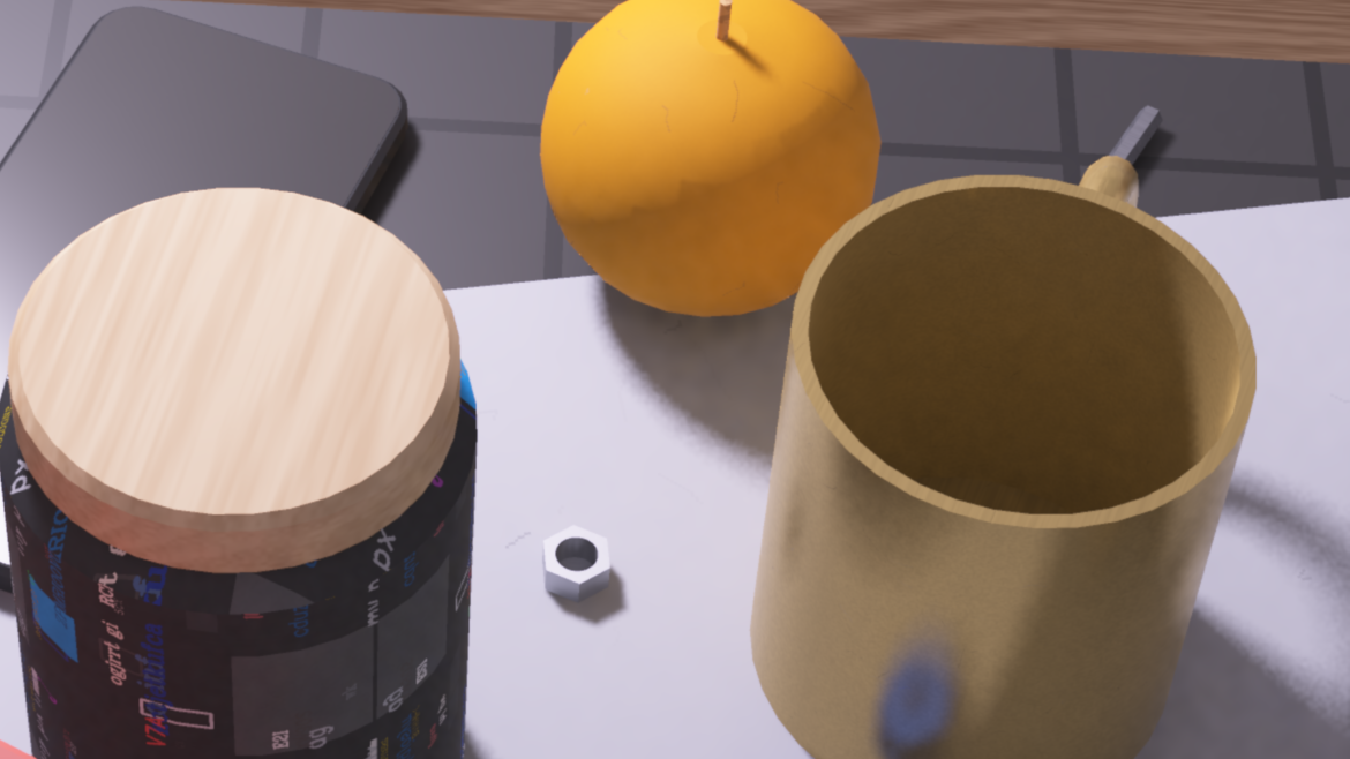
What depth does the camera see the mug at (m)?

0.752 meters

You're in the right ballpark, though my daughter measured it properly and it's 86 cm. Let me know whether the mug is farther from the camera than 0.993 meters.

no

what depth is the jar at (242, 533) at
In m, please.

0.692 meters

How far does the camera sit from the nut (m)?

0.864 meters

